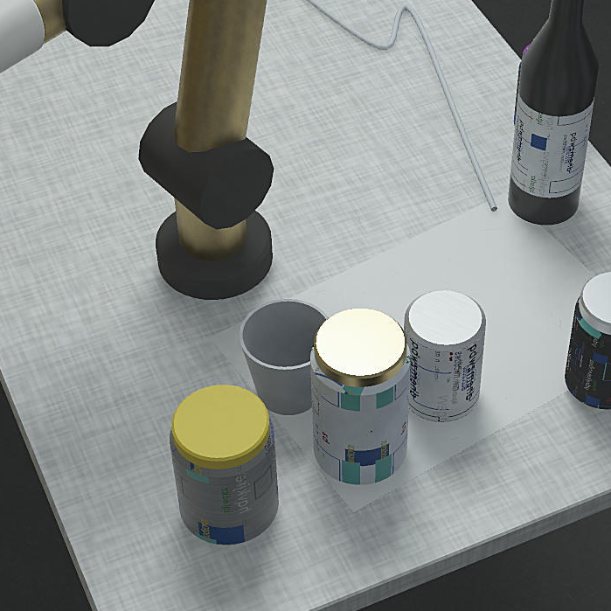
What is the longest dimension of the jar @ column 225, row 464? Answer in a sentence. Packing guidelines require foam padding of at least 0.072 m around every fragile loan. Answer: The overall length of the jar @ column 225, row 464 works out to 0.14 m.
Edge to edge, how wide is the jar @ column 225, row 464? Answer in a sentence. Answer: Edge to edge, the jar @ column 225, row 464 spans 0.09 m.
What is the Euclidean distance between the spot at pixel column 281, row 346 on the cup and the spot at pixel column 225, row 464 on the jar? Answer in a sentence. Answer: The direct distance between the spot at pixel column 281, row 346 on the cup and the spot at pixel column 225, row 464 on the jar works out to 0.23 m.
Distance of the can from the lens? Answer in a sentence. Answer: Relative to the camera, the can sits at a depth of 1.37 m.
